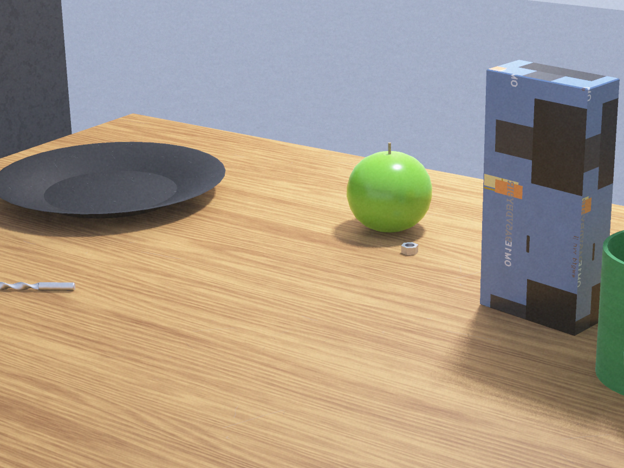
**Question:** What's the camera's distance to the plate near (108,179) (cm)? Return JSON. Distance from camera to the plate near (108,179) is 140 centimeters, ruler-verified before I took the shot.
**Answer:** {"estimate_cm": 140}

